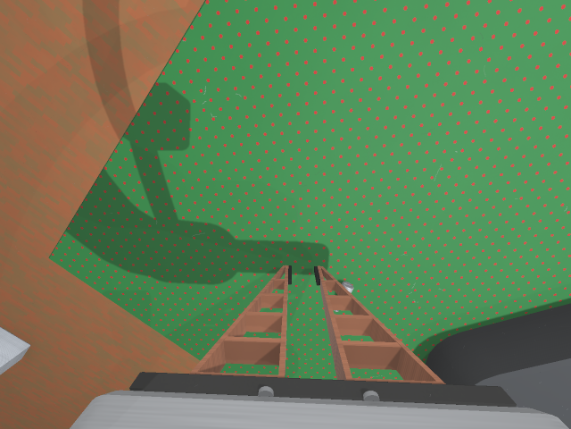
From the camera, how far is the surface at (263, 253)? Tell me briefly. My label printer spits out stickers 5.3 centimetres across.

The depth is 16.7 centimetres.

